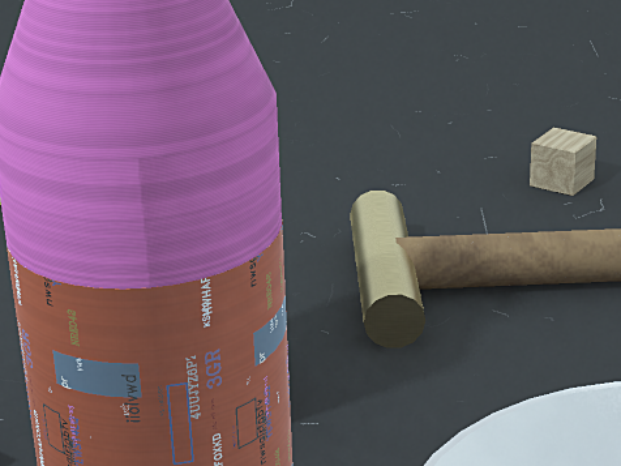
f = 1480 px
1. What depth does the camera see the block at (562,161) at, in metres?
About 0.777 m.
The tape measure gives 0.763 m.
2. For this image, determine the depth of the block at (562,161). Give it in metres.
0.763 m.
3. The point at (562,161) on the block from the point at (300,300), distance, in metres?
About 0.176 m.
